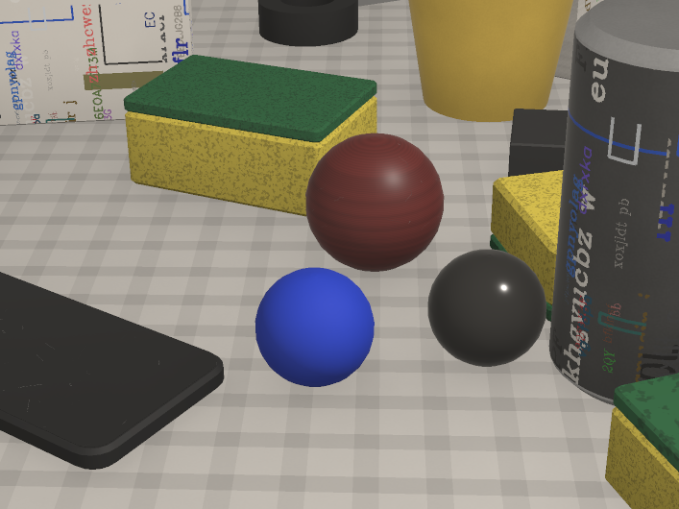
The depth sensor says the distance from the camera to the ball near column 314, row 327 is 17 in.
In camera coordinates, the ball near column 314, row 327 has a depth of 17 in.
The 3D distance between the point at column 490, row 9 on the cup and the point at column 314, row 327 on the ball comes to 10 in.
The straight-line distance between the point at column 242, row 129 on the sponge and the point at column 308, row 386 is 6 in.
